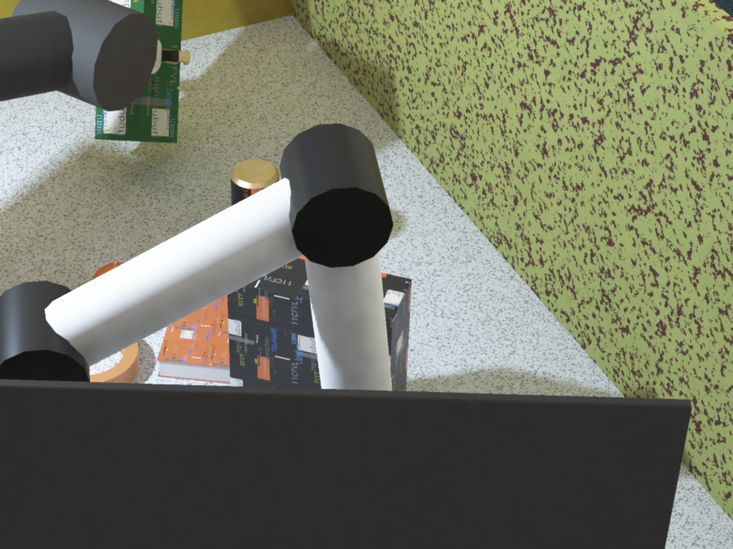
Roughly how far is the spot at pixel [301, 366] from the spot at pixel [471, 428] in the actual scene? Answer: About 54 centimeters
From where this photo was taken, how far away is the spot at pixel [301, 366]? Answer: About 171.3 centimeters
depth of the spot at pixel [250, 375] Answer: About 174.2 centimeters
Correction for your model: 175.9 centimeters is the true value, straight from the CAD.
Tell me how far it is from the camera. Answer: 175.9 centimeters
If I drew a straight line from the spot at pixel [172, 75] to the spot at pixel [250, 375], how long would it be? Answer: About 52.8 centimeters
